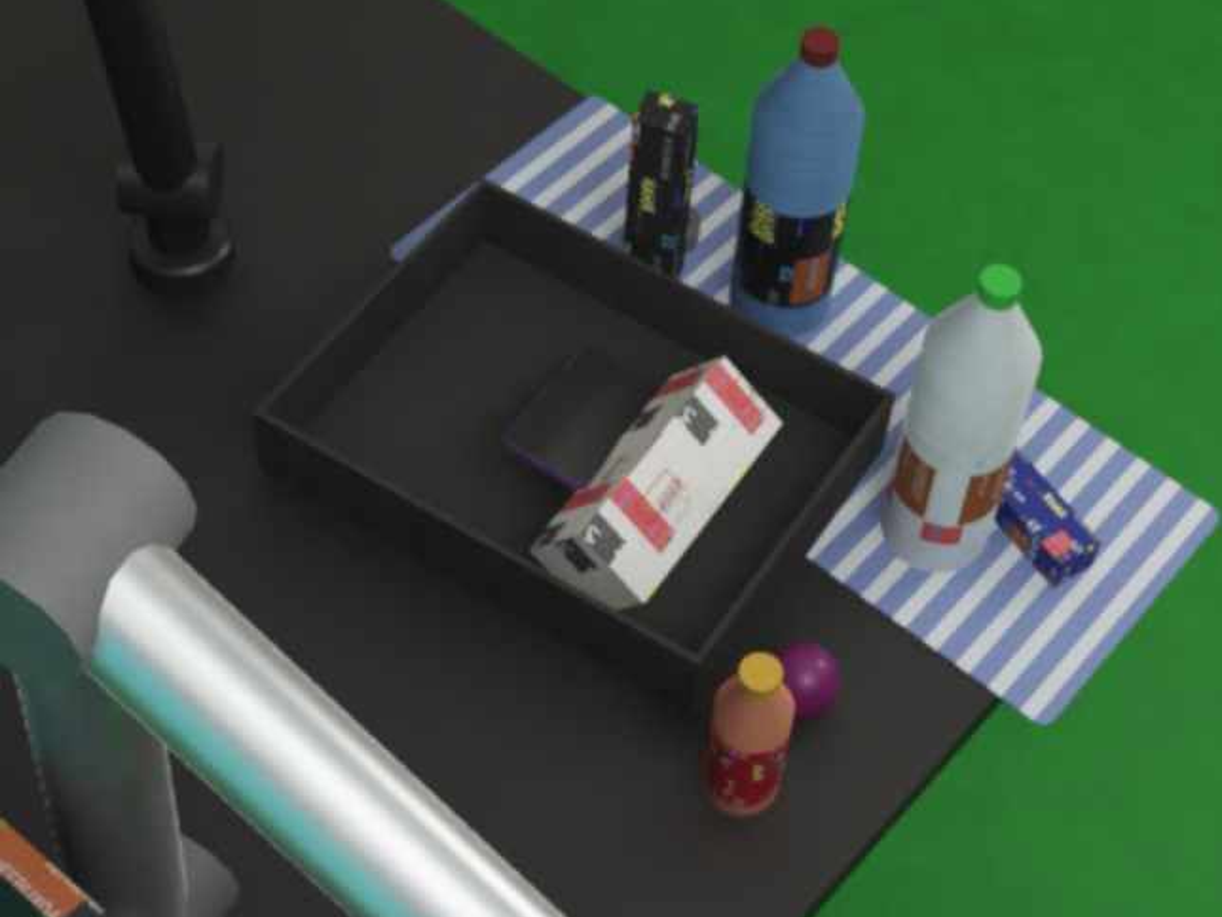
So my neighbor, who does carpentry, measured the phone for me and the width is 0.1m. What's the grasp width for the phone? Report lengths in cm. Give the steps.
True size ≈ 10.0 cm (from the question)
There's nothing to calculate: the width is 10.0 cm.
